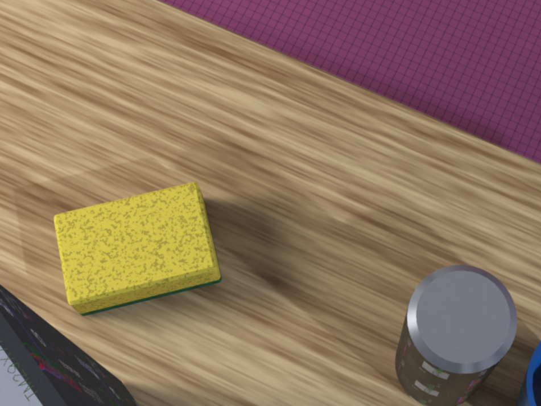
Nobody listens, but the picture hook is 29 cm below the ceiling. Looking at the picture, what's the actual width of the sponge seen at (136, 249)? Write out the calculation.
Depth ≈ 63.1 cm
Endpoints: (123, 198), (147, 299)
Size in pixels = sqrt((147 - 123)^2 + (299 - 198)^2) = 104 px
Focal length ≈ 1060 px
Real size = depth * size in pixels / focal length = 63.1 * 104 / 1060 = 6.2 cm
